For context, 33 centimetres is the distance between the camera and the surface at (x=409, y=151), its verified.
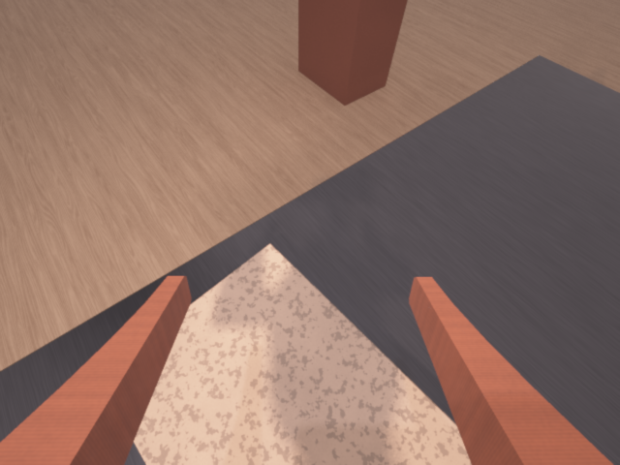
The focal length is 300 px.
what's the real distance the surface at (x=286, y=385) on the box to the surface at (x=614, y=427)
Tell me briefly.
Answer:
21.9 centimetres
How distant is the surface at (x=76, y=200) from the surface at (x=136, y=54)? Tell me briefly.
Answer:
Straight line: 97.7 centimetres.
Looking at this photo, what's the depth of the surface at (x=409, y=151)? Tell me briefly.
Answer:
According to the information above, 33 centimetres.
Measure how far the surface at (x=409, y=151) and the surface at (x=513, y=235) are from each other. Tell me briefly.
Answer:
Straight line: 13.2 centimetres.
